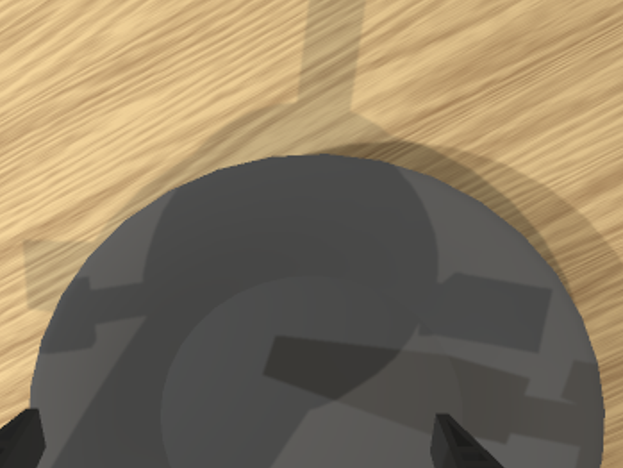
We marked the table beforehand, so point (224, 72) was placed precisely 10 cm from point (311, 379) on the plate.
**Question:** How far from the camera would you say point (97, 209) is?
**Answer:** About 18.9 cm

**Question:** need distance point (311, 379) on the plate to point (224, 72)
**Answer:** 10 cm

